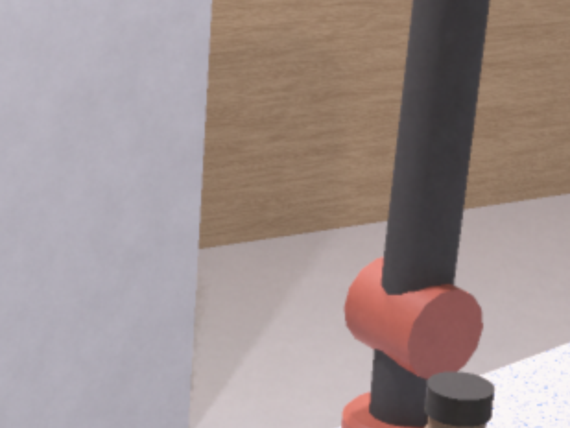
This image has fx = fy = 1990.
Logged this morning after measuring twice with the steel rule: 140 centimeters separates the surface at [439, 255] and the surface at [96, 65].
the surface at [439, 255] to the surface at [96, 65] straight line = 140 centimeters
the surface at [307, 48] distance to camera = 324.2 centimeters
